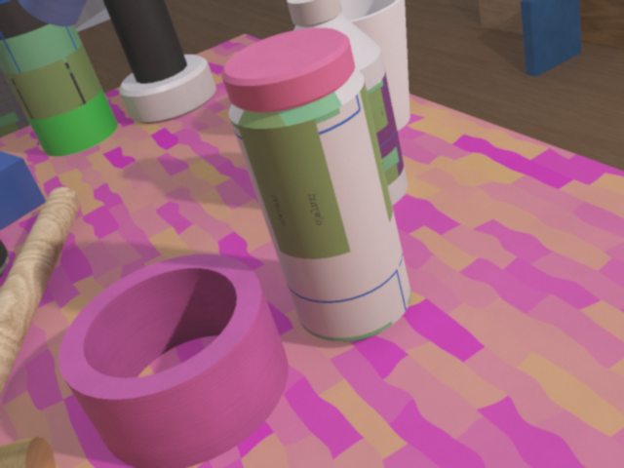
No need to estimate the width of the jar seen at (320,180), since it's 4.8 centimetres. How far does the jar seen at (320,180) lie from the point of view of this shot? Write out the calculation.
Actual size = 4.8 cm (from the question)
Endpoints: (260, 207), (382, 166)
Size in pixels = sqrt((382 - 260)**2 + (207 - 166)**2) = 129 px
Focal length ~ 700 px
Distance = focal length * actual size / size in pixels = 700 * 4.8 / 129 = 26.0 cm
